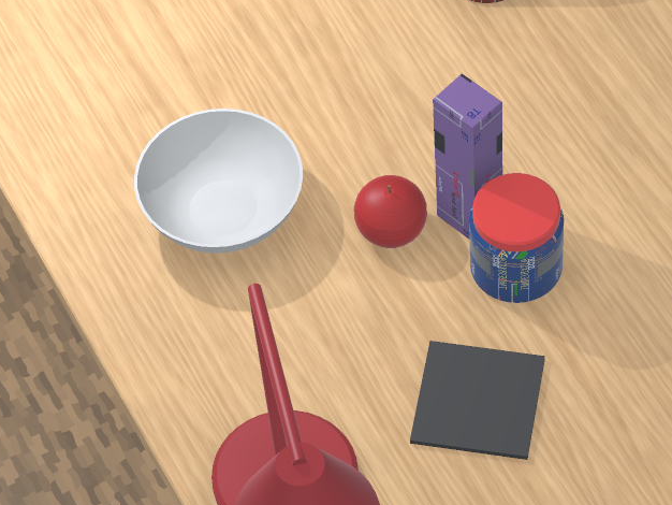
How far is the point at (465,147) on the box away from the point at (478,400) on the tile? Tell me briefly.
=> It's about 23 cm.
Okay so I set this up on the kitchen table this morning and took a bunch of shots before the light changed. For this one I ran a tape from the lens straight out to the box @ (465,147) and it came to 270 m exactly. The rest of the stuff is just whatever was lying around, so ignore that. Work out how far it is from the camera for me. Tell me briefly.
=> 270 m can't be right. It looks like about 268 cm.
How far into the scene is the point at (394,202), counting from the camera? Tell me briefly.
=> 276 cm or so.
